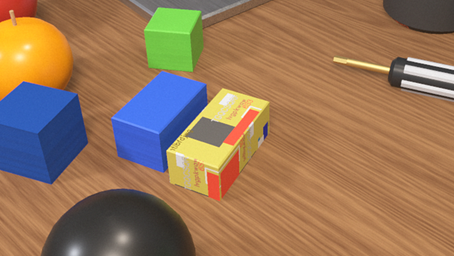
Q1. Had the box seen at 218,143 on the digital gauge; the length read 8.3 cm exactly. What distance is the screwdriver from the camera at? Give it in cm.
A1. The depth is 48.9 cm.

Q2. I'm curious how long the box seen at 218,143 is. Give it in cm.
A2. It's 8.3 cm.

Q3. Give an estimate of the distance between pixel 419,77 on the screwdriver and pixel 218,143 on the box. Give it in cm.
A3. Straight line: 18.2 cm.

